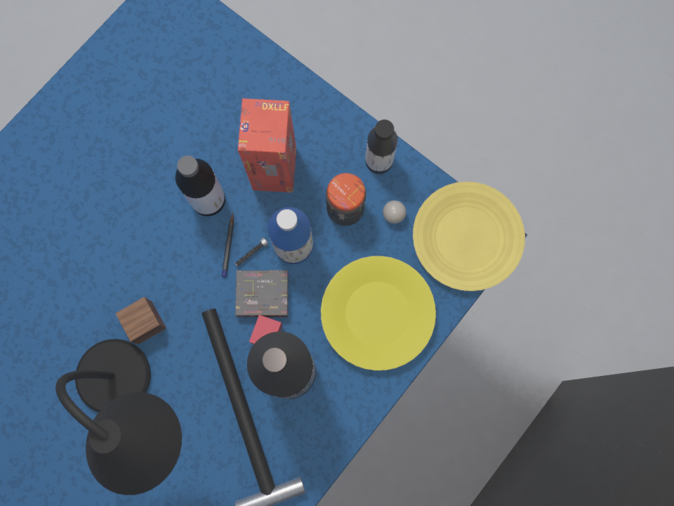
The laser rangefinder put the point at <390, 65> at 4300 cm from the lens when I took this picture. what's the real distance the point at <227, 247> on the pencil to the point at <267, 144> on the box 24.5 cm
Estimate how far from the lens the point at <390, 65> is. About 225.2 cm, going by the photo. Is 4300 cm a typo?
